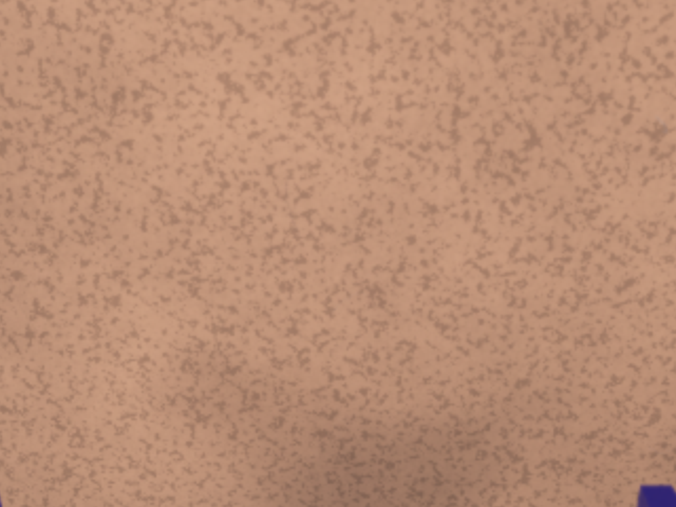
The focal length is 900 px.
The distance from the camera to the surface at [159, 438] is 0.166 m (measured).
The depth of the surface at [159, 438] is 0.166 m.
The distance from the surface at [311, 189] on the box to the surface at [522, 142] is 0.033 m.
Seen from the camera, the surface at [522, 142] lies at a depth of 0.131 m.
